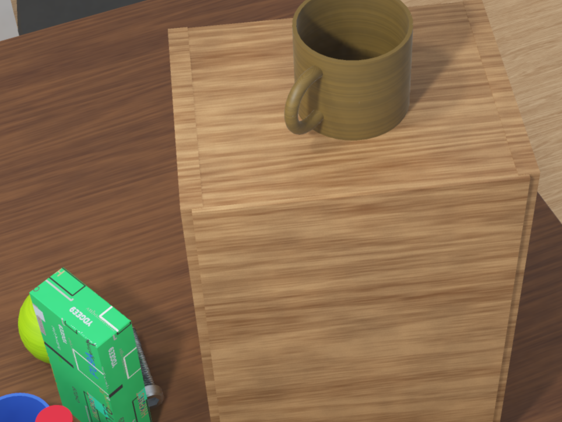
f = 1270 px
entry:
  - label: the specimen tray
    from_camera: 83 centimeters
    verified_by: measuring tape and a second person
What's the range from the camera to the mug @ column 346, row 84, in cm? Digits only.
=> 90
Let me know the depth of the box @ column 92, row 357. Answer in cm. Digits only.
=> 108
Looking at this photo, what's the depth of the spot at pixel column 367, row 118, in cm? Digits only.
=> 93
